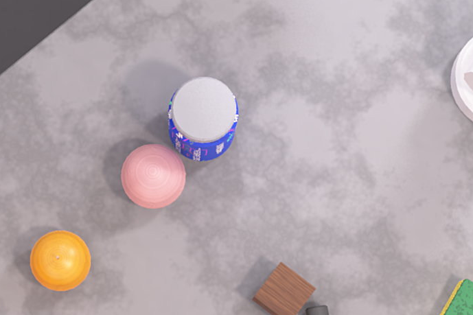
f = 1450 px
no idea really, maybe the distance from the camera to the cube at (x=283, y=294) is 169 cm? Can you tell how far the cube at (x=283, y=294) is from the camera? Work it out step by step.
Real size ≈ 4.4 cm
Edge pixels: (266, 280), (301, 307)
Apparent size = √((301 - 266)² + (307 - 280)²) = 44 px
Depth = focal length × real size / apparent size = 1450 × 4.4 / 44 = 145.0 cm
